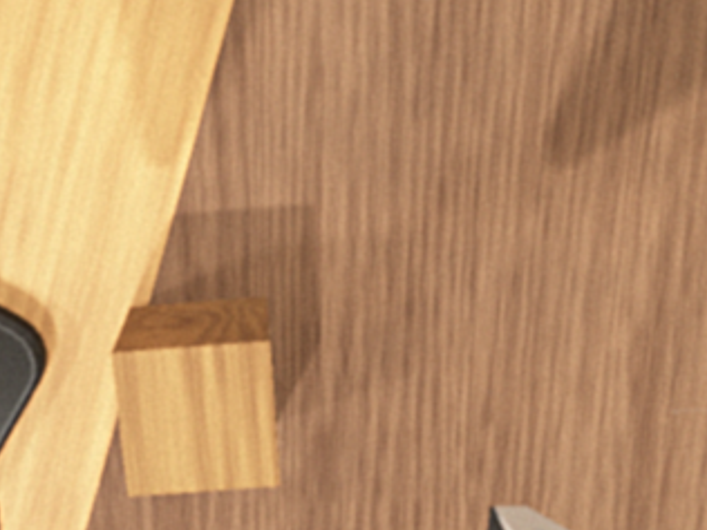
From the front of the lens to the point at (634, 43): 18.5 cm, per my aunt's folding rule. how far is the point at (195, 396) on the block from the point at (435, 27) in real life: I get 7.9 cm.
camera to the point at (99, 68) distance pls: The camera is 17.5 cm from the point at (99, 68).
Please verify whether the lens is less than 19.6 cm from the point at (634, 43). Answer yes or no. yes
